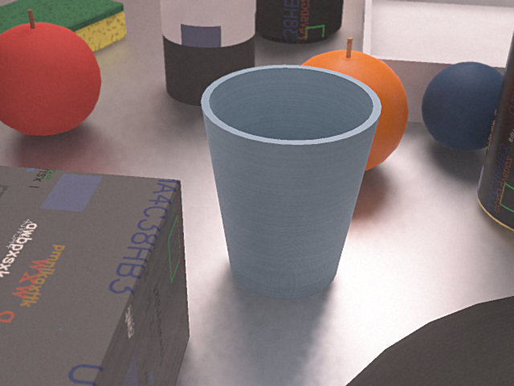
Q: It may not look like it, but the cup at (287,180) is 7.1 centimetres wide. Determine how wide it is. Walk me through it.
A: Physical span ≈ 7.1 cm (given)
There's nothing to calculate: the width is 7.1 cm.
